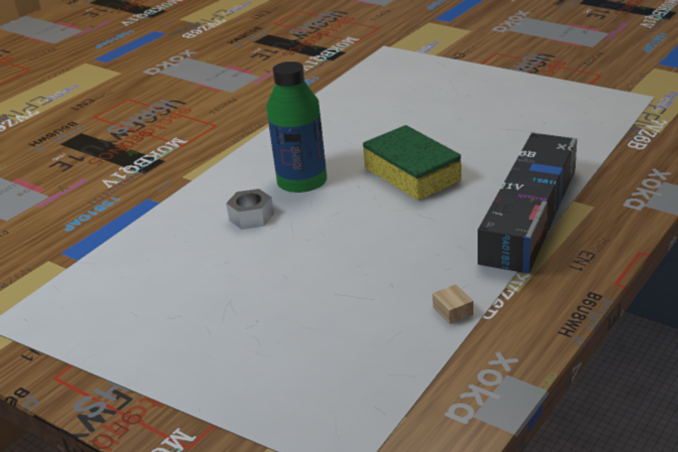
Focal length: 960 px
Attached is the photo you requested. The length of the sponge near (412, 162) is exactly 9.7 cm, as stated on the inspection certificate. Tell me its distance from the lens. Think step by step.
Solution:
Physical size ≈ 9.7 cm (as stated)
Endpoints: (369, 139), (452, 184)
Size in pixels = √((452 − 369)² + (184 − 139)²) = 94 px
Distance from the camera = focal length × physical size ÷ size in pixels = 960 × 9.7 ÷ 94 = 99.1 cm
